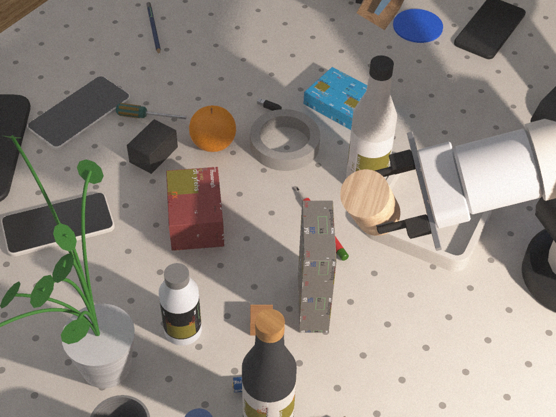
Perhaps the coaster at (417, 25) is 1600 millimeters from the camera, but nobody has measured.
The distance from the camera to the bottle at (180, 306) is 1120 millimeters.
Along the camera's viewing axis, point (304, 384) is 1155 millimeters out.
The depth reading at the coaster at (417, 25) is 1591 millimeters.
